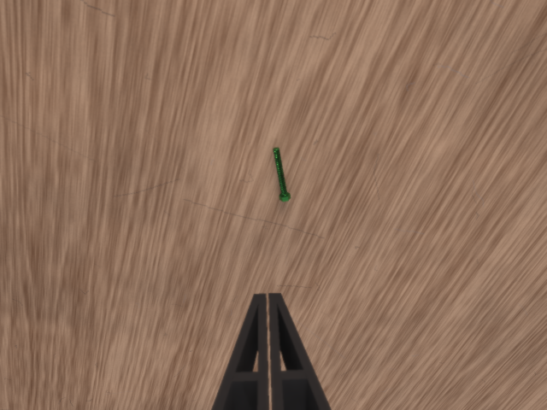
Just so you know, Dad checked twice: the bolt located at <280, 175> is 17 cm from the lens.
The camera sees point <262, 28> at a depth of 14.3 cm.
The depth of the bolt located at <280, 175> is 17 cm.
